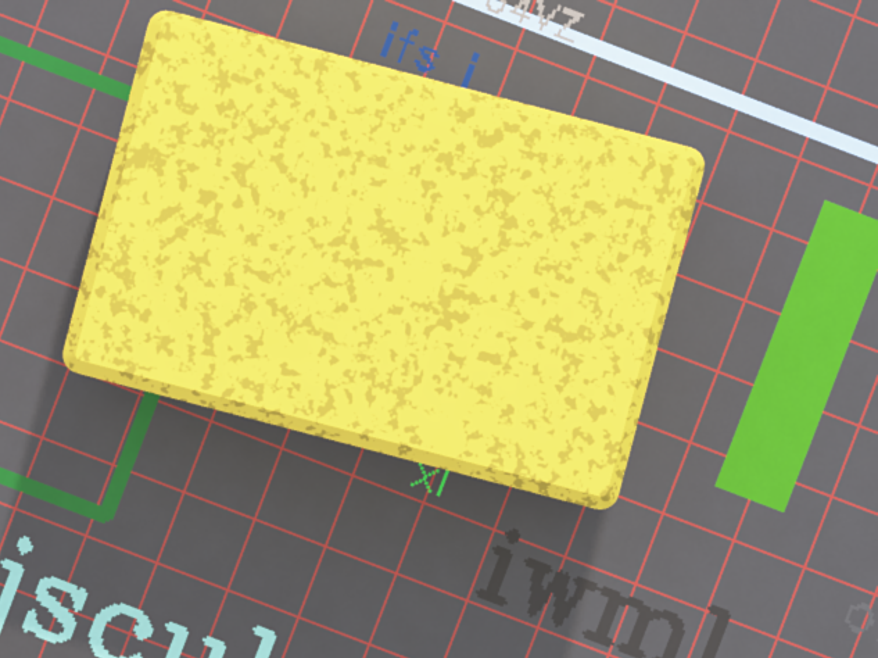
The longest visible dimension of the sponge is 9 centimetres.
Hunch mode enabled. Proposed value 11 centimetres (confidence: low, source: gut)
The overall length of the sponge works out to 9 centimetres.
